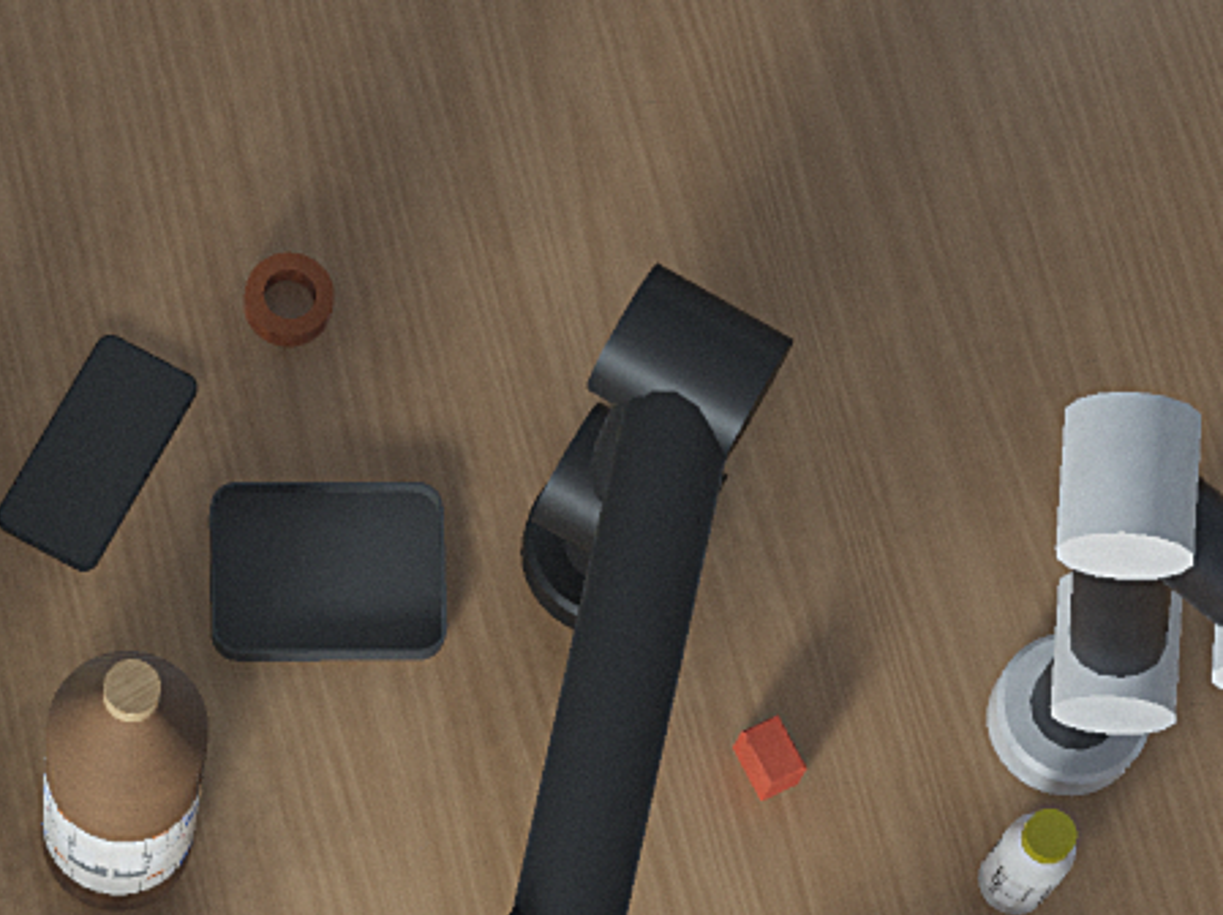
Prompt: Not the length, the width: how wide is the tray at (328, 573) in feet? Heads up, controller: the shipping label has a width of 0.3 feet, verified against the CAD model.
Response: Roughly 0.5 feet.

